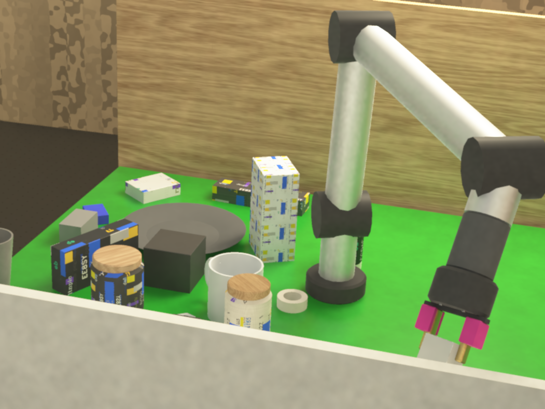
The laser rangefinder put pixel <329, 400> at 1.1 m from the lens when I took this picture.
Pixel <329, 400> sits 1.1 m from the camera.
